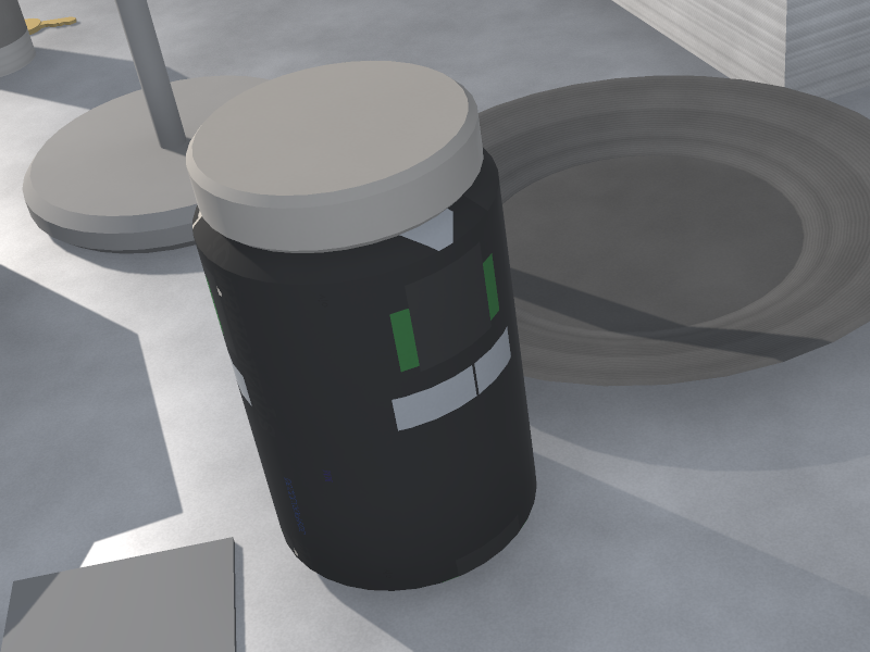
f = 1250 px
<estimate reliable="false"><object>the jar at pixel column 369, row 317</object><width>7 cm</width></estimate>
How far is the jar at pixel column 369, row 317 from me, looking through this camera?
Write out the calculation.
True size ≈ 7.2 cm
Edges: (226, 344), (514, 308)
Size in the image = √((514 − 226)² + (344 − 308)²) = 290 px
Distance from the camera = focal length × true size / size in the image = 1250 × 7.2 / 290 = 31.0 cm
